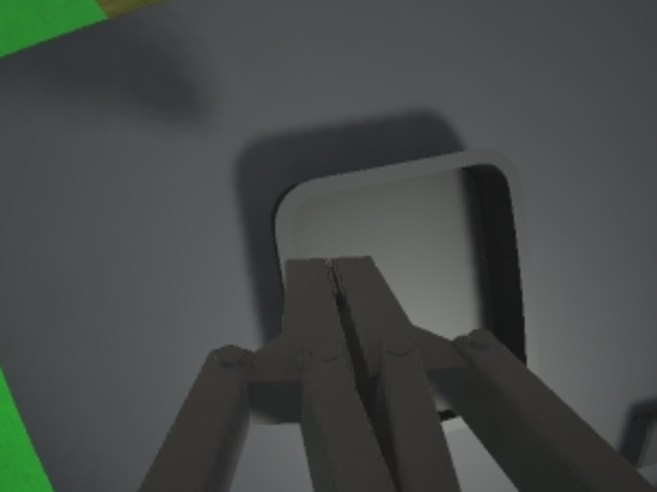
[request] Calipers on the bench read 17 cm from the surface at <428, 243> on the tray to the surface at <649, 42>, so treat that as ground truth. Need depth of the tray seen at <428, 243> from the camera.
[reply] around 20.3 cm
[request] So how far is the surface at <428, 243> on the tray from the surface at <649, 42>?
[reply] 17 cm
